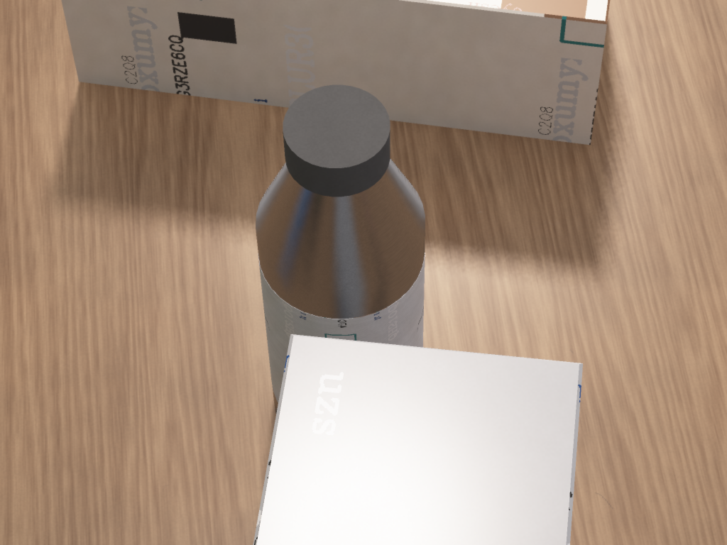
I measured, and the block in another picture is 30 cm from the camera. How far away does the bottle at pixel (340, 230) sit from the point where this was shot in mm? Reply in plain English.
The bottle at pixel (340, 230) has a depth from the camera of 530 millimeters.
